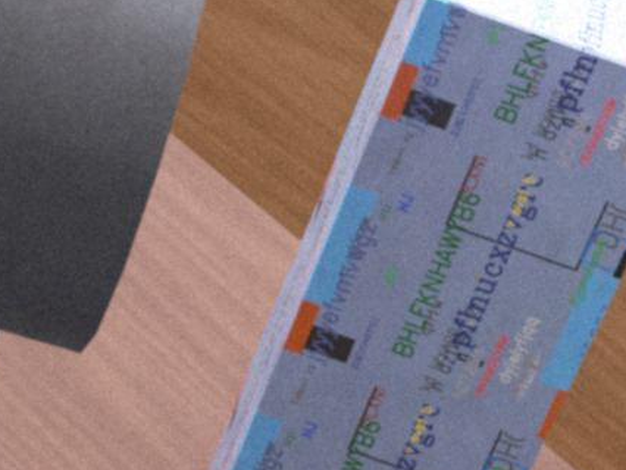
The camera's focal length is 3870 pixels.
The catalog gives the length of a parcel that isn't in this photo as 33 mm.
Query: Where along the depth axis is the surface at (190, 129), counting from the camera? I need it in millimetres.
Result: 2422 mm
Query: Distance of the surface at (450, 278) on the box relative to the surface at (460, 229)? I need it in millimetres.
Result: 15 mm
